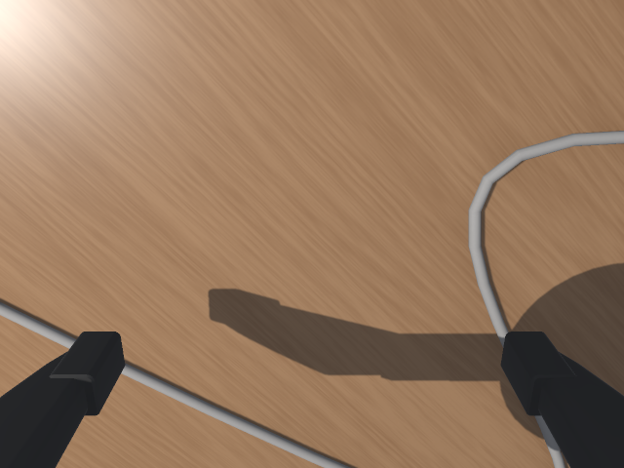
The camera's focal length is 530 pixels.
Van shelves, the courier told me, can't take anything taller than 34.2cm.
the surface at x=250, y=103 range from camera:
16cm
